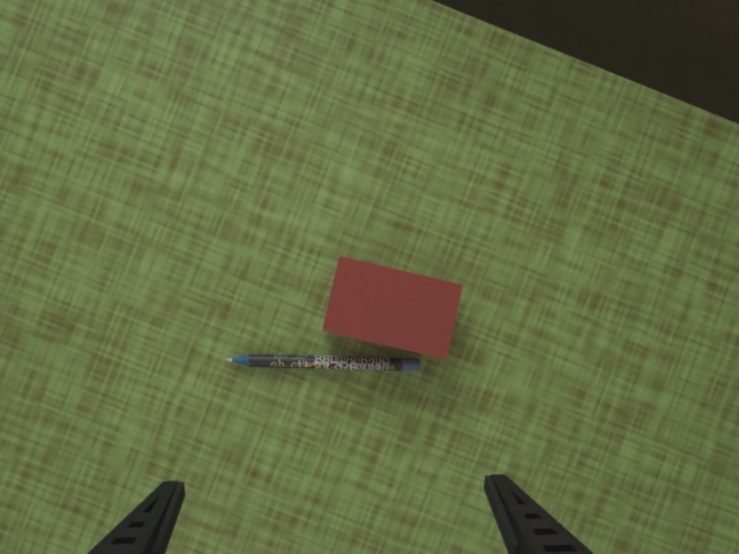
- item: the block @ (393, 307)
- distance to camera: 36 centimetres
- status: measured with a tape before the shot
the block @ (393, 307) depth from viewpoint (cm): 36
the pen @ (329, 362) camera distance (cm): 38
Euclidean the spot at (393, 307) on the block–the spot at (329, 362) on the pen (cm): 6
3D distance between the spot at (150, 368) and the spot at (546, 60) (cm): 37
